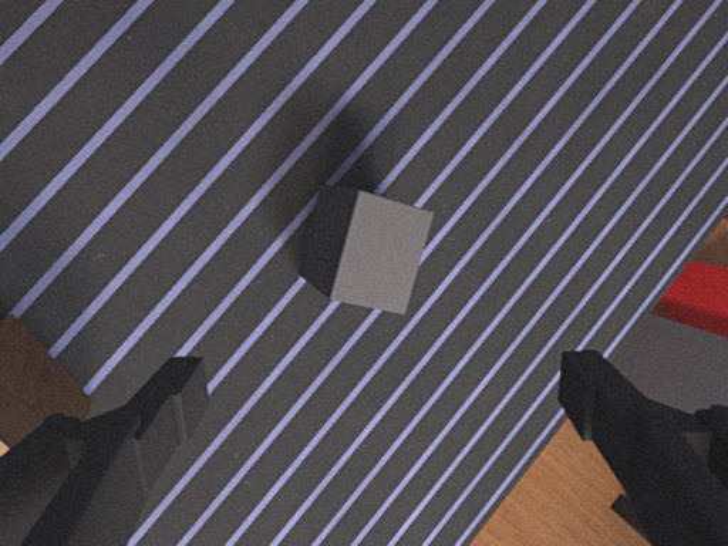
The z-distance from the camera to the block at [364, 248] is 258mm.
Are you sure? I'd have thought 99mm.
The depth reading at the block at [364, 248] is 258mm.
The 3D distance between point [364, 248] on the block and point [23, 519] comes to 177mm.
